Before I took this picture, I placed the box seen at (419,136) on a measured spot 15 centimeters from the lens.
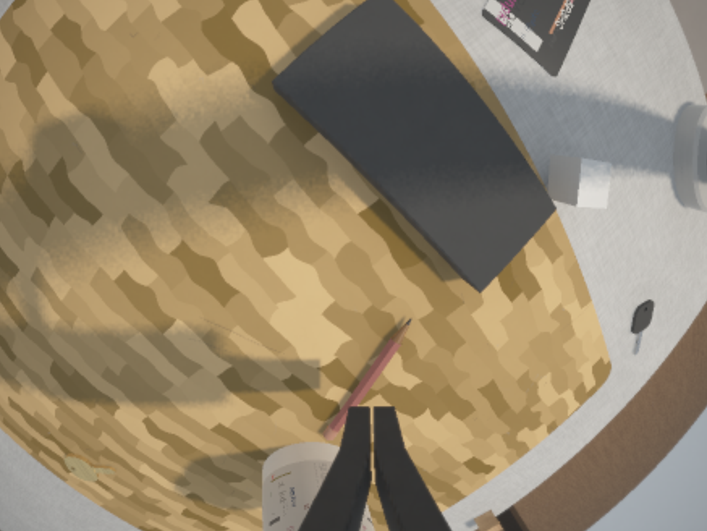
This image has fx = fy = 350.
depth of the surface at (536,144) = 19 centimeters.
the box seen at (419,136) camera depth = 15 centimeters.
